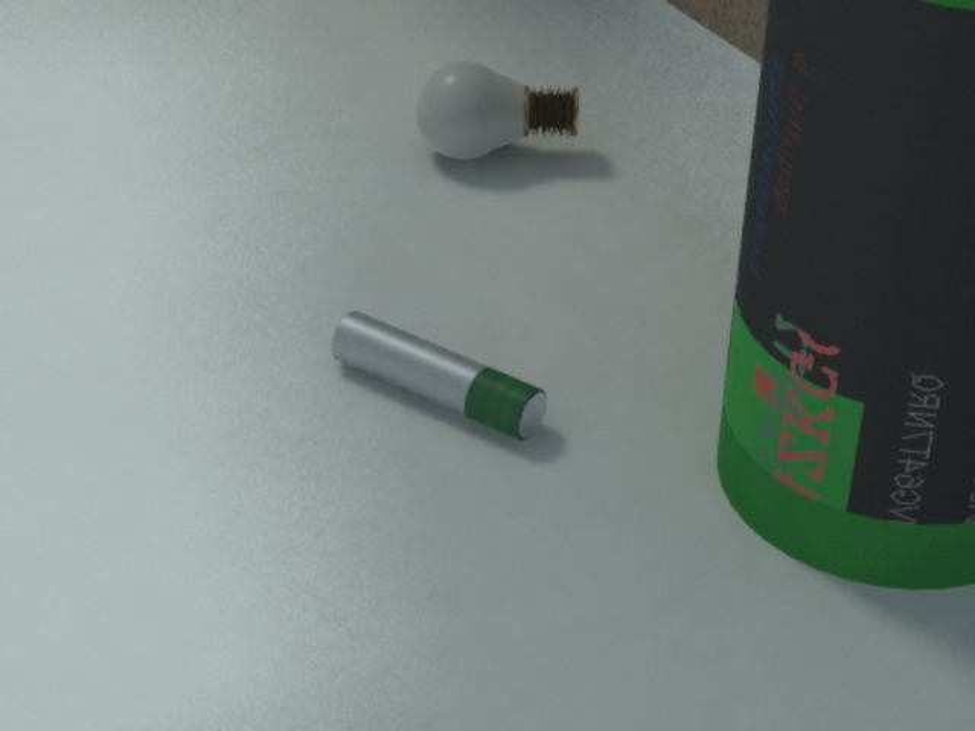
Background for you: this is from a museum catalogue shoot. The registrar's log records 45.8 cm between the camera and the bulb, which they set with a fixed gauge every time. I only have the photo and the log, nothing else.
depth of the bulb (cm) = 45.8
